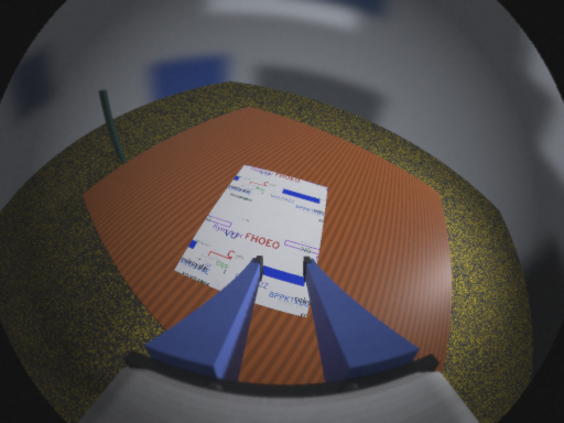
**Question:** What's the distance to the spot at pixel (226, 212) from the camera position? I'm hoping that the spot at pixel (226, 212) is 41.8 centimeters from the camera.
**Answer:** Depth: 34.1 centimeters.

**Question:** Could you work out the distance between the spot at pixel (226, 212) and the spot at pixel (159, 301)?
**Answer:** ~19.9 centimeters

